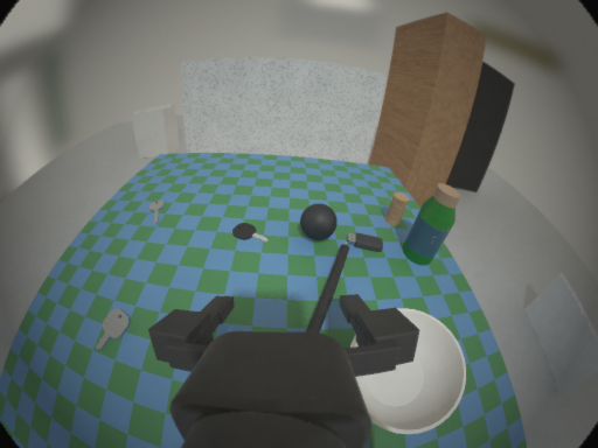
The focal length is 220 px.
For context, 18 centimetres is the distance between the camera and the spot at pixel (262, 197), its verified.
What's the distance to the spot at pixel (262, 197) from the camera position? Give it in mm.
180 mm.
